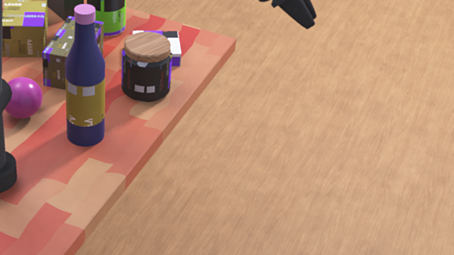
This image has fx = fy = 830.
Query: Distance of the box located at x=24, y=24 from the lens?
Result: 148cm
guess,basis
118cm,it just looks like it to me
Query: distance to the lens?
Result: 148cm
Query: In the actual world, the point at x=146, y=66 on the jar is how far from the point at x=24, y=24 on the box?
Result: 25cm
